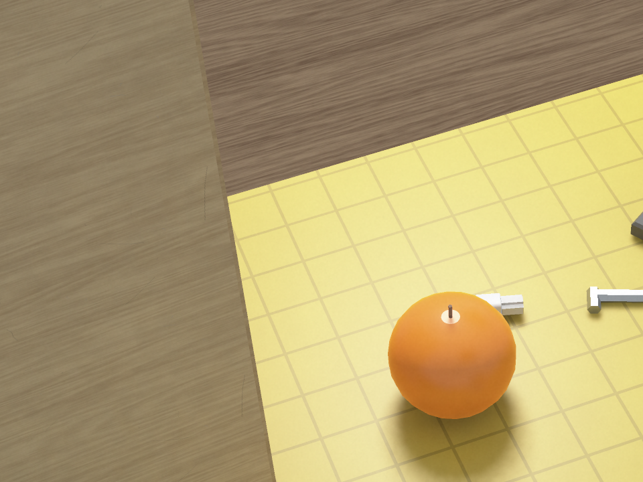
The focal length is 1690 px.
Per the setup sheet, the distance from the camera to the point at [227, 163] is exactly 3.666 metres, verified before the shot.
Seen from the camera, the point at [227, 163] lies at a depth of 3.666 metres.
